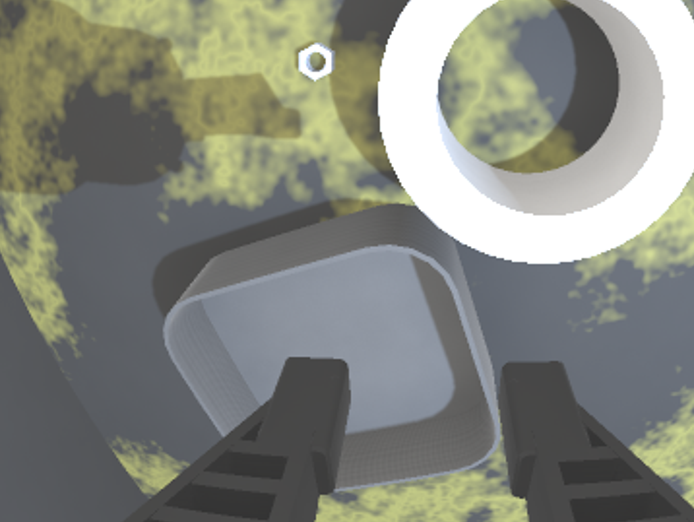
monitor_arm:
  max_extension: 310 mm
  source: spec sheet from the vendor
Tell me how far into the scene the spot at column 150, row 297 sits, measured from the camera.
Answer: 273 mm
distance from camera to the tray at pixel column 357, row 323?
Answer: 255 mm
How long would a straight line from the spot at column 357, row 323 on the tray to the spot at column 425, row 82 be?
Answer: 132 mm
